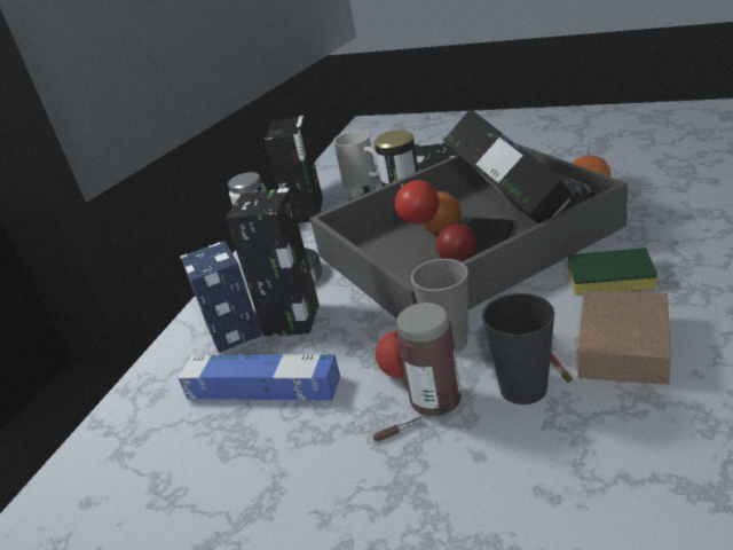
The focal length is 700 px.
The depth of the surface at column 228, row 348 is 1.011m.
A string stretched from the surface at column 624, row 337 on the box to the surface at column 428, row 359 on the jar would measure 0.24m.
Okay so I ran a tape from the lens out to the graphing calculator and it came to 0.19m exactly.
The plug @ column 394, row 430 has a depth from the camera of 0.806m.
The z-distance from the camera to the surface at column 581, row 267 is 0.982m.
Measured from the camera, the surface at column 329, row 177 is 1.461m away.
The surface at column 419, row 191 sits 1.073m from the camera.
